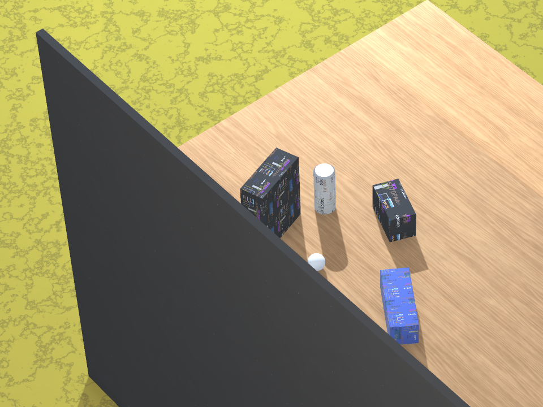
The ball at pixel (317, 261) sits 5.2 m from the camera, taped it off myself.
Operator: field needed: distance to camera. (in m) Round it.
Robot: It's 5.2 m away.
